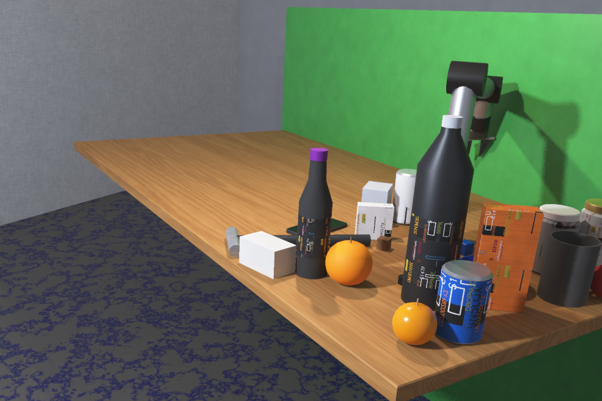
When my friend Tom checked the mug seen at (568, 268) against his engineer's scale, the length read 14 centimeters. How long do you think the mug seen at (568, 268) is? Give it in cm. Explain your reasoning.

Real size = 14.0 cm (as stated)
Answer: 14.0 cm
